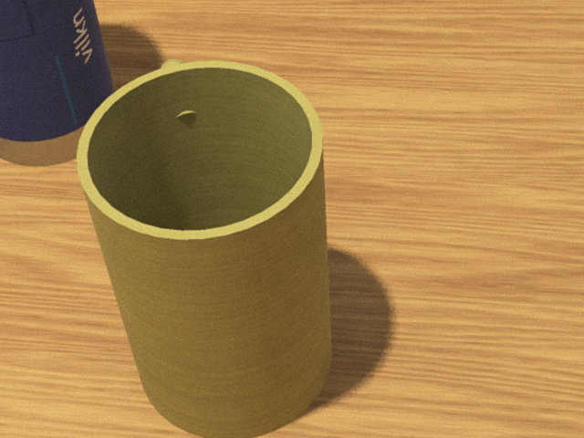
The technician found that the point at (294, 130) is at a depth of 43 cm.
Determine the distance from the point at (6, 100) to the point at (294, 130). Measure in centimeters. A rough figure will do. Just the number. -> 20
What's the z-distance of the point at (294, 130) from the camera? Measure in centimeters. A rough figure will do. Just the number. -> 43
